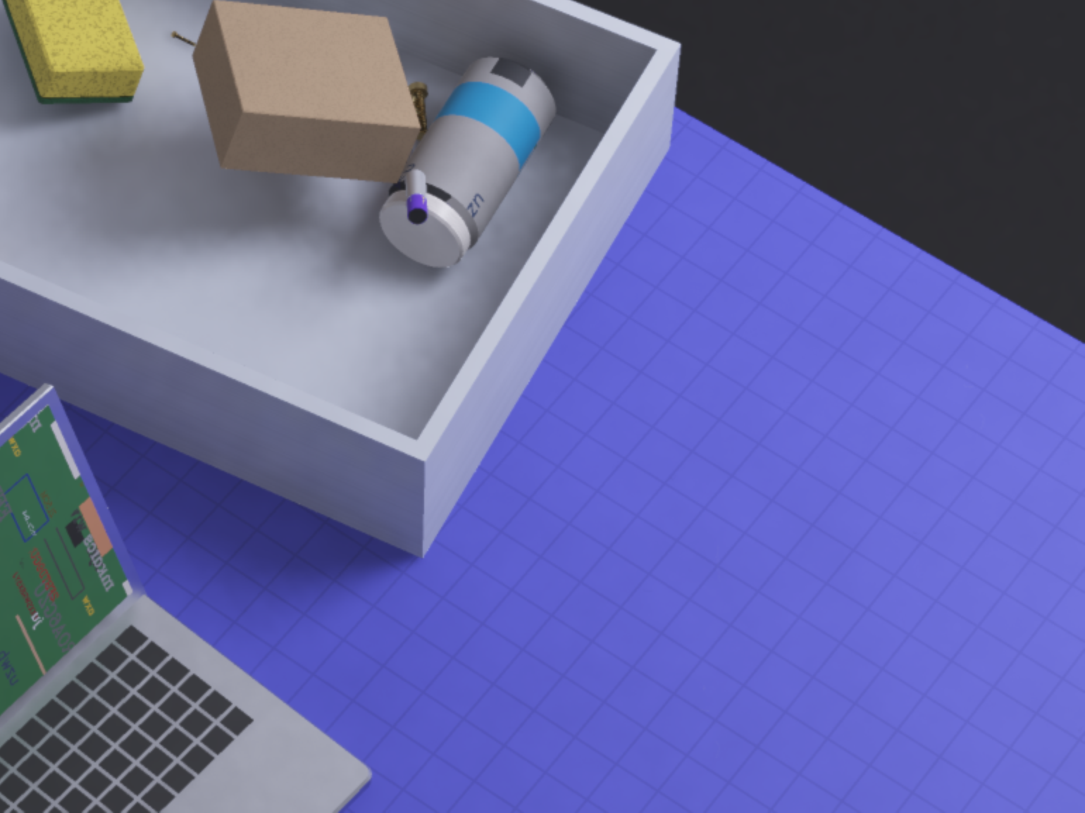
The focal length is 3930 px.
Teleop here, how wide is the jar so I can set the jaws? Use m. 0.07
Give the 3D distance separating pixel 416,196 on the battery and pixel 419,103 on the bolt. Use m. 0.17
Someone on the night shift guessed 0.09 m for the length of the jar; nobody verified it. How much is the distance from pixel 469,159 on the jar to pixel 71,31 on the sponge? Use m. 0.32
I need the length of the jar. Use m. 0.16
